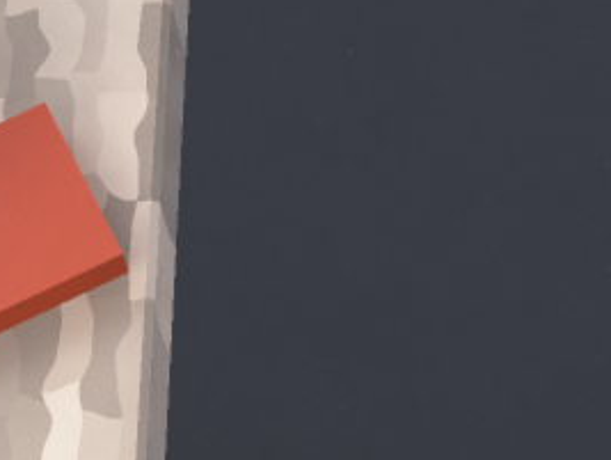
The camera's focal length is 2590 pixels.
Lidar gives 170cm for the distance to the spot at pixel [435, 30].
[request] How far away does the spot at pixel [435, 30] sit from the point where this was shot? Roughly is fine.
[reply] 170cm from the camera.
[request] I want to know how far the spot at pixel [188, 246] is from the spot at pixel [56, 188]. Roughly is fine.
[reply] 99cm
